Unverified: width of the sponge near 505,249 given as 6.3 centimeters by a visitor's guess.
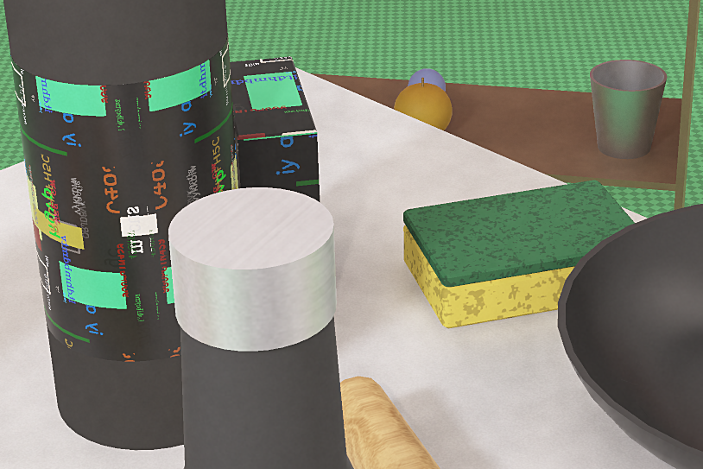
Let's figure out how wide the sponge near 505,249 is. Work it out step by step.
Distance from the camera ≈ 70.8 cm
Edge pixels: (410, 271), (600, 241)
Apparent size = √((600 − 410)² + (271 − 241)²) = 192 px
Focal length ≈ 1670 px
Real size = distance from the camera × apparent size ÷ focal length = 70.8 × 192 ÷ 1670 = 8.1 cm
